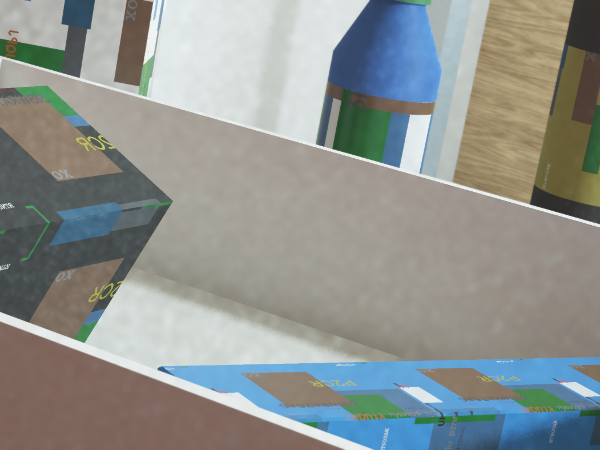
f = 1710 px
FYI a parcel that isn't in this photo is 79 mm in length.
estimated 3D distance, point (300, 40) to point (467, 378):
3658 mm
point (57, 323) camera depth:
553 mm
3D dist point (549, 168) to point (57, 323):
387 mm
